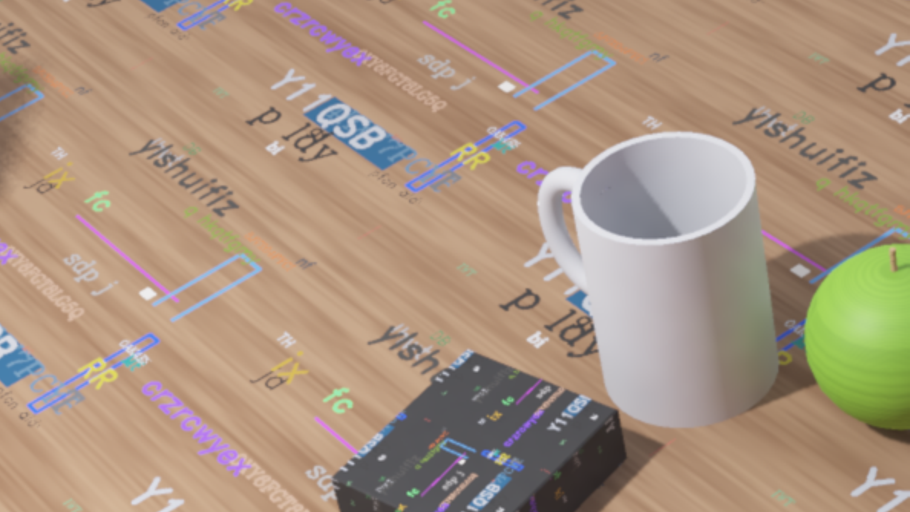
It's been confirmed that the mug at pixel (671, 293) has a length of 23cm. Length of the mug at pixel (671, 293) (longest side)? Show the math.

Actual size ≈ 23.0 cm (your figure)
So the length is 23.0 cm.
